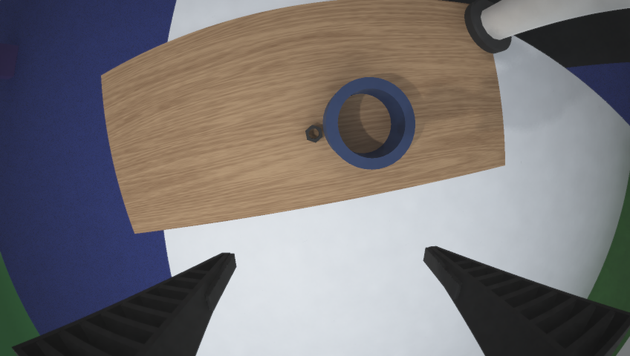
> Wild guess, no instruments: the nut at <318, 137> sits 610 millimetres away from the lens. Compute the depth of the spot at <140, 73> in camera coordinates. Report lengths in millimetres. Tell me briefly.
The spot at <140, 73> has a depth from the camera of 271 millimetres.
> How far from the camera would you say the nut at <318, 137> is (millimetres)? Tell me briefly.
The distance from the camera to the nut at <318, 137> is 293 millimetres.
